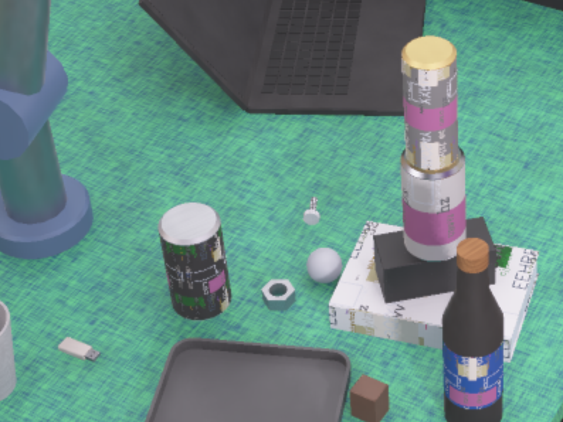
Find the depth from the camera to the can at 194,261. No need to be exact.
approx. 1.6 metres
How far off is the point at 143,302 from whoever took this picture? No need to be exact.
approx. 1.7 metres
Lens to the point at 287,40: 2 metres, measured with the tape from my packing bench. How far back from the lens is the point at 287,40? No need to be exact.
2 metres
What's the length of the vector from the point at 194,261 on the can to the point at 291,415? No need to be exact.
approx. 0.2 metres
